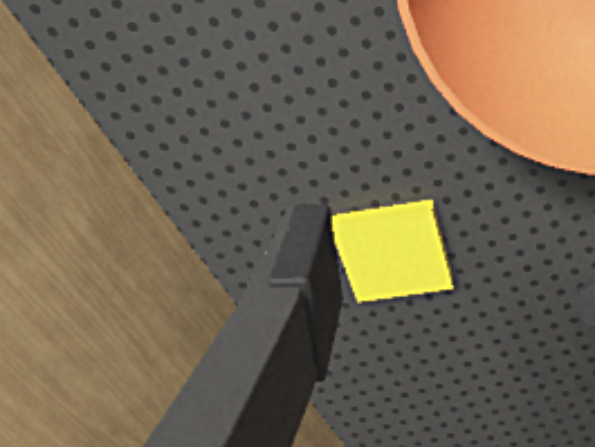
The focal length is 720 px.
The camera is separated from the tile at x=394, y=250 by 324 millimeters.
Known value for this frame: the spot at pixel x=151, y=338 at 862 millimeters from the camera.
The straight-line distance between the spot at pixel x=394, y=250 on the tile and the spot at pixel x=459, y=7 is 125 millimeters.
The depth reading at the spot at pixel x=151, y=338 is 862 millimeters.
